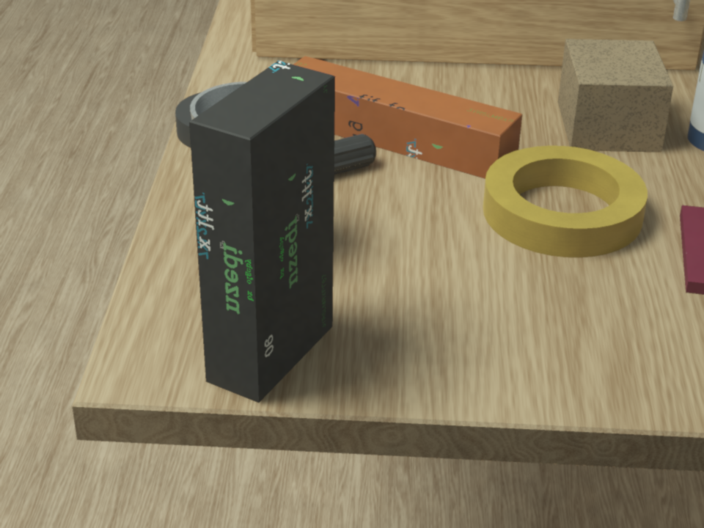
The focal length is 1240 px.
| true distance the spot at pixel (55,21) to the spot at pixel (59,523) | 61.3 inches |
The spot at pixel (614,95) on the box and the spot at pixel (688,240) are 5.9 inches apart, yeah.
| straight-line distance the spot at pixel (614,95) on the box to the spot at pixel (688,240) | 5.9 inches |
